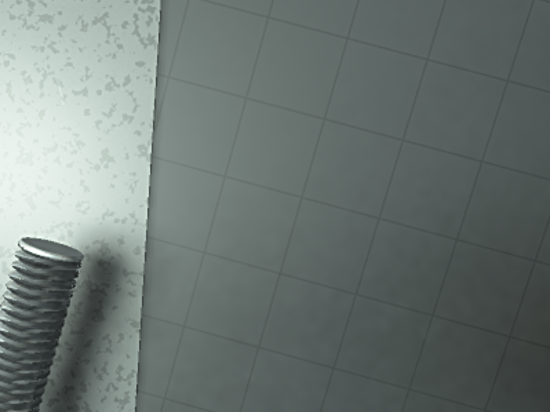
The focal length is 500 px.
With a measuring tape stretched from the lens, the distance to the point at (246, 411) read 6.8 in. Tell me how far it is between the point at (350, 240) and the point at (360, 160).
1.1 in

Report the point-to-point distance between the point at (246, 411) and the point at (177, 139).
3.9 in

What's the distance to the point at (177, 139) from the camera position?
6.7 in

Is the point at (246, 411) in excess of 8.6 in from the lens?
no

